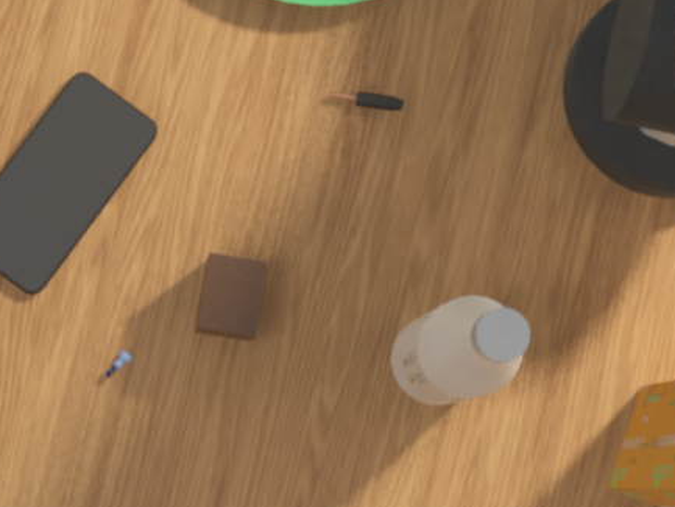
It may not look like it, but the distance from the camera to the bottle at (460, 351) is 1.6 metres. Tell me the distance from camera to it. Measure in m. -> Along the camera's viewing axis, the bottle at (460, 351) is 1.6 metres out.
